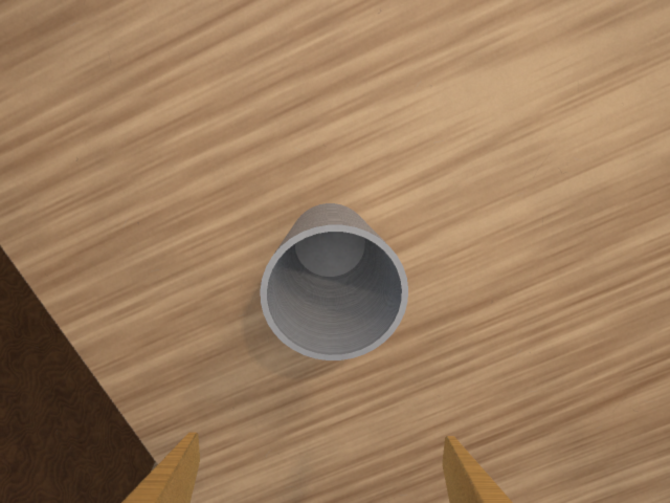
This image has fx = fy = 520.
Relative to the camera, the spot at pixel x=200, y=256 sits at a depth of 0.311m.
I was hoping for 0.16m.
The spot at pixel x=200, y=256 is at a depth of 0.311m.
